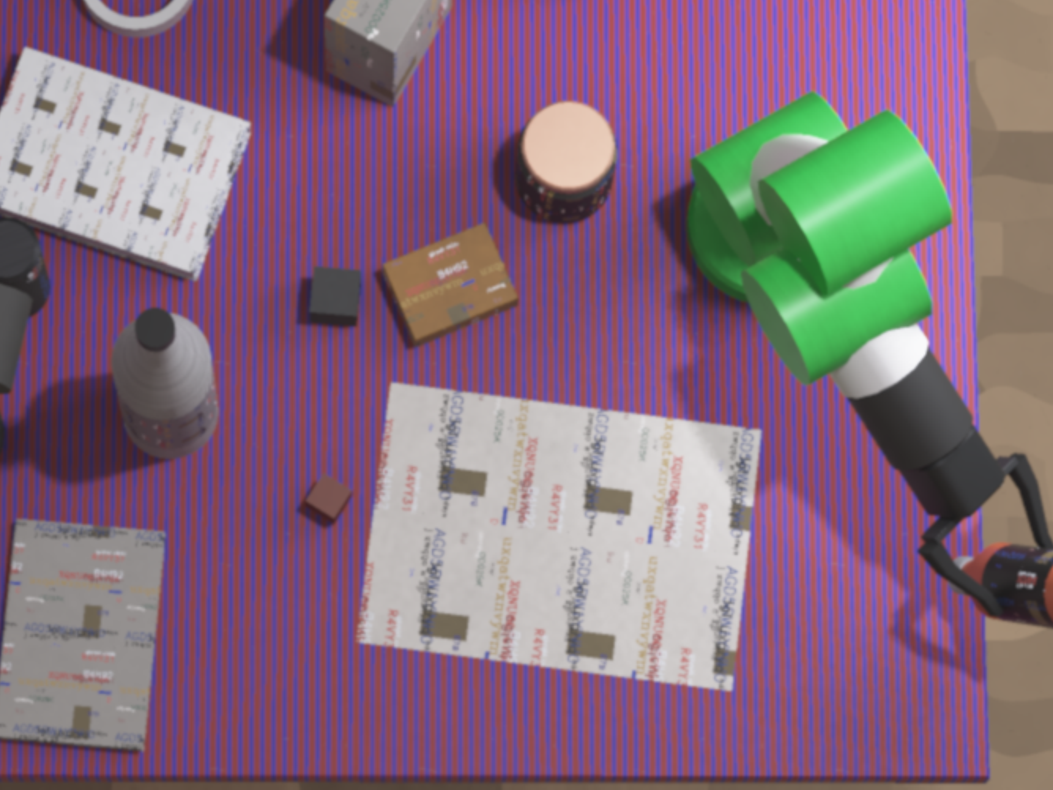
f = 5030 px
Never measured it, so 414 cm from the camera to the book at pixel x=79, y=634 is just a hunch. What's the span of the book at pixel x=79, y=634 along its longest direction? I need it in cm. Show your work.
Distance ≈ 394.5 cm
Edges: (68, 743), (90, 525)
Apparent span = sqrt((90 - 68)^2 + (743 - 525)^2) = 219 px
Actual span = distance * apparent span / focal length = 394.5 * 219 / 5030 = 17.2 cm
